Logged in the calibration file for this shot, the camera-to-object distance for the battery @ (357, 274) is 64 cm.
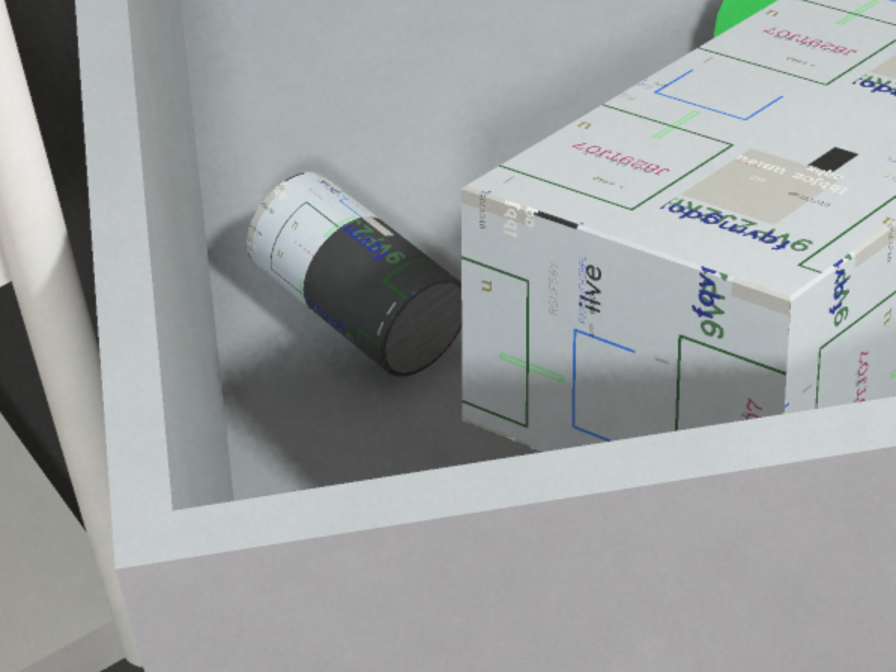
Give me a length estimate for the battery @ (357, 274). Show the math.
Distance from the camera ≈ 64.0 cm (as stated)
Edge pixels: (264, 199), (448, 346)
Size in the image = √((448 − 264)² + (346 − 199)²) = 236 px
Focal length ≈ 2860 px
Physical size = distance from the camera × size in the image / focal length = 64.0 × 236 / 2860 = 5.3 cm
